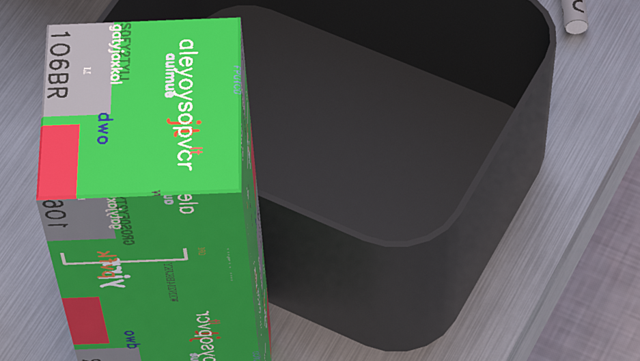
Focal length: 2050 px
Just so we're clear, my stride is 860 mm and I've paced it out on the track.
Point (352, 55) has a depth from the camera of 880 mm.
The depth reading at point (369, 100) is 866 mm.
